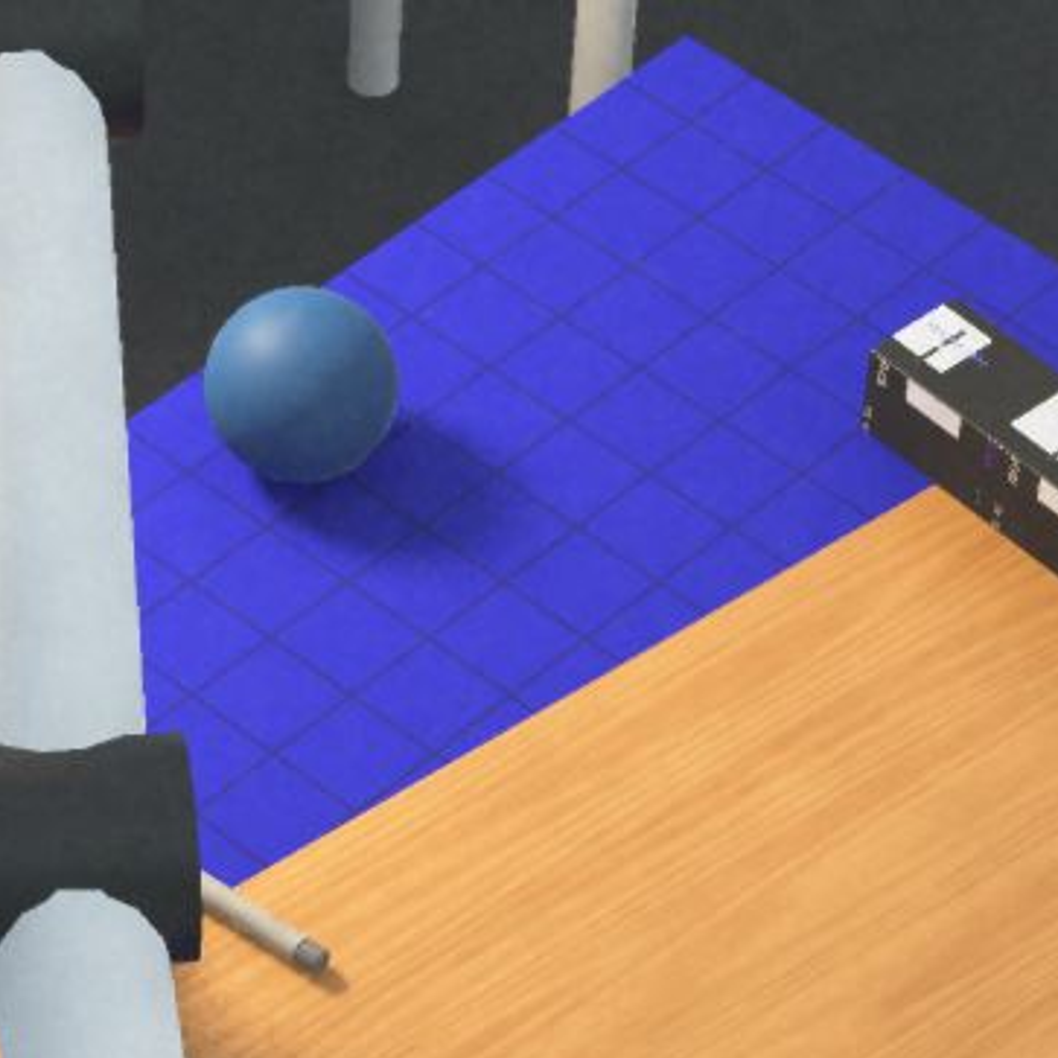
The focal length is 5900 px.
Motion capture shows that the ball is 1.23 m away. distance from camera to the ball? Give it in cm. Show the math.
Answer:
Depth = 123.0 cm (as stated)
There's nothing to calculate: the depth is 123.0 cm.
